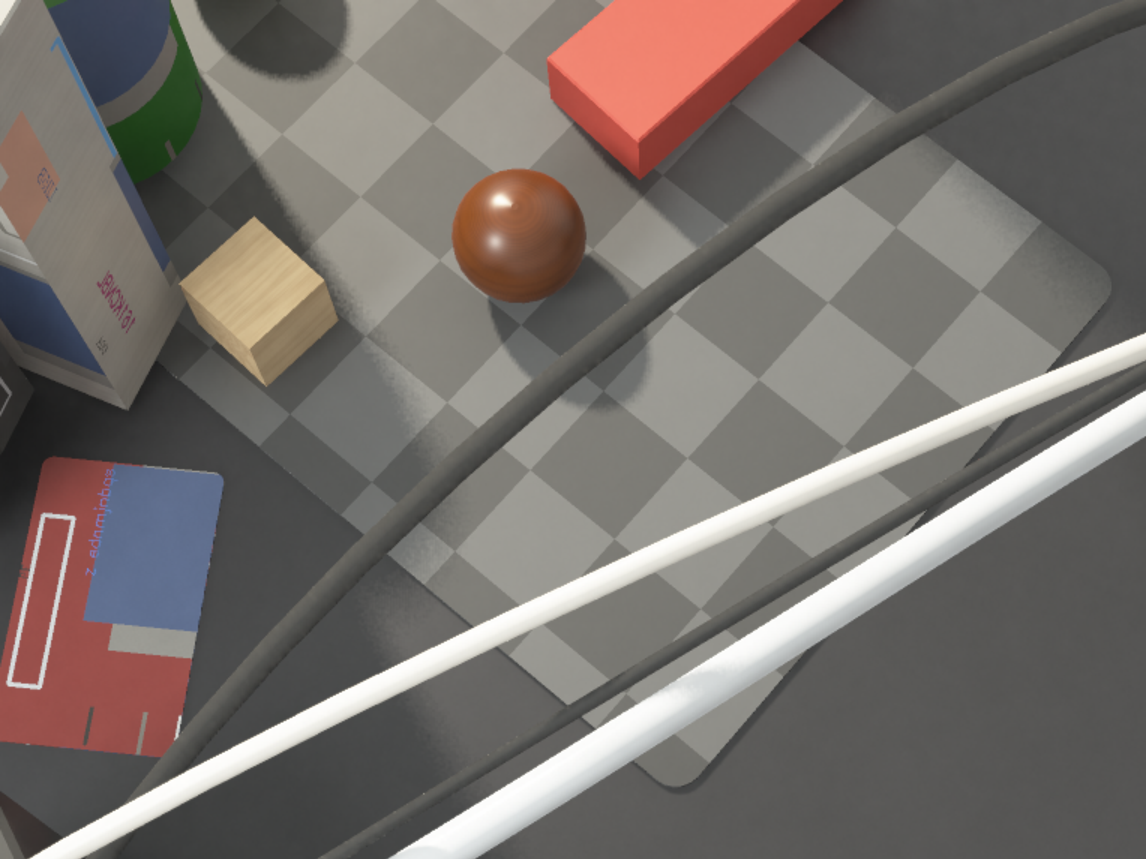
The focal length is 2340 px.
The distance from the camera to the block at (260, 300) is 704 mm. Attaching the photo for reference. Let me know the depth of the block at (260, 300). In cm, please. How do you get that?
Distance from the camera ≈ 70.4 cm, as given
No estimate is needed, so the answer is 70.4 cm.
